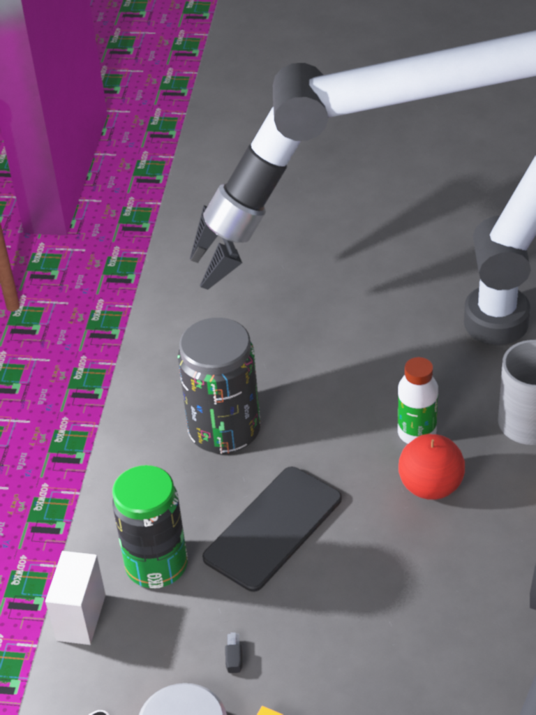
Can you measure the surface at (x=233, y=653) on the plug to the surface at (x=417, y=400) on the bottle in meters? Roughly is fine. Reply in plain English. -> I'd say 0.3 metres.
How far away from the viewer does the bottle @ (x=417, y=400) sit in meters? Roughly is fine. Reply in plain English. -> 1.6 metres or so.
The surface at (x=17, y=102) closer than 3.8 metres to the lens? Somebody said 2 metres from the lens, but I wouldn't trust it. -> yep
